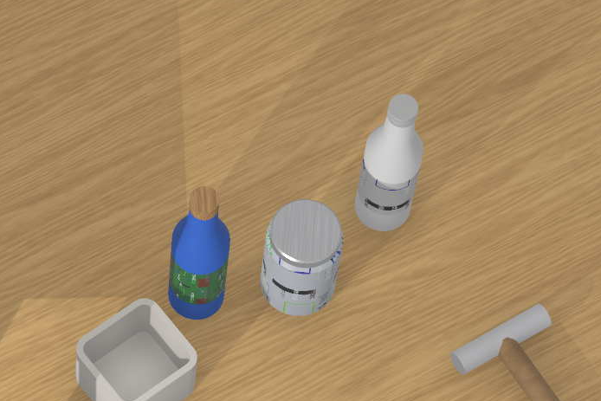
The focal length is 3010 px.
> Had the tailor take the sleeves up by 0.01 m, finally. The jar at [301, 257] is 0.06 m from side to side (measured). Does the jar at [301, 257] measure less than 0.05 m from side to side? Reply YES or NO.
NO
